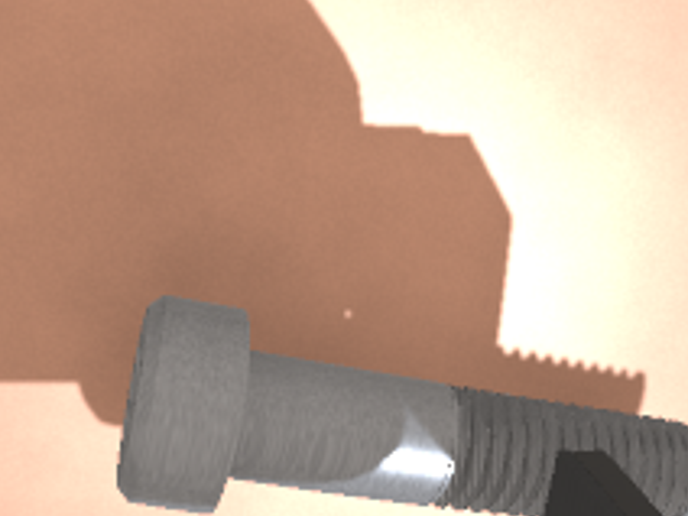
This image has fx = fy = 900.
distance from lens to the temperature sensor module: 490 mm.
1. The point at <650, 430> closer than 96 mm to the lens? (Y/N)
N
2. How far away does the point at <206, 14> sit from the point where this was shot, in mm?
130 mm
